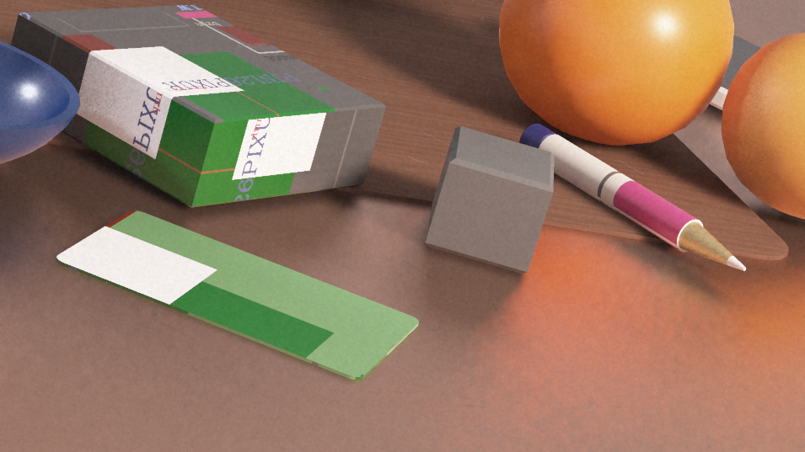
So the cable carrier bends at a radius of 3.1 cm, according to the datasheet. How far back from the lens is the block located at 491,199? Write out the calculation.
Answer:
Physical size ≈ 3.2 cm
Endpoints: (437, 184), (544, 215)
Size in pixels = sqrt((544 - 437)^2 + (215 - 184)^2) = 111 px
Focal length ≈ 2660 px
Distance from the camera = focal length * physical size / size in pixels = 2660 * 3.2 / 111 = 76.7 cm
